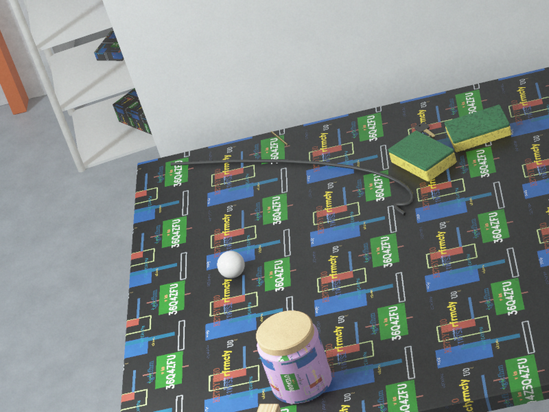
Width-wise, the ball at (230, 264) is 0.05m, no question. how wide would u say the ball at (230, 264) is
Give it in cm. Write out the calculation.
Physical span = 5.0 cm (your figure)
No estimate is needed, so the answer is 5.0 cm.
